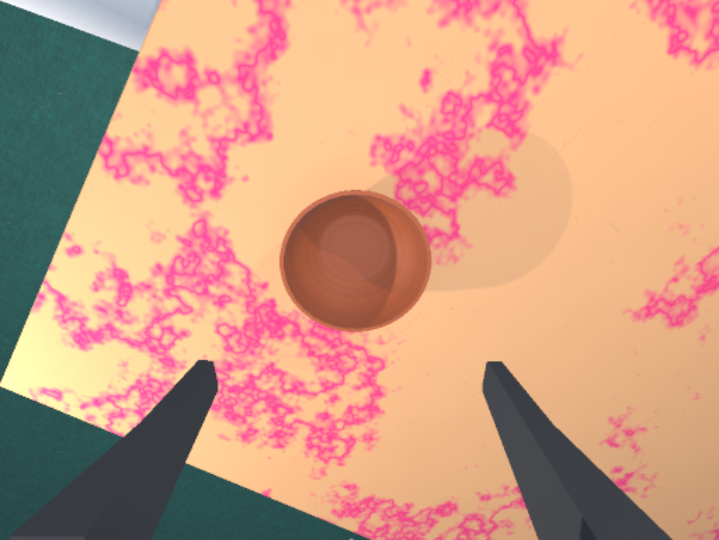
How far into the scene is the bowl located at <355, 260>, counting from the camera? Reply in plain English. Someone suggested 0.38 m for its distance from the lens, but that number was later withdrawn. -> The distance from the camera to the bowl located at <355, 260> is 0.295 m.
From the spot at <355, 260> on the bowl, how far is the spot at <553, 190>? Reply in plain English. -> Between the spot at <355, 260> on the bowl and the spot at <553, 190>, the distance is 0.172 m.
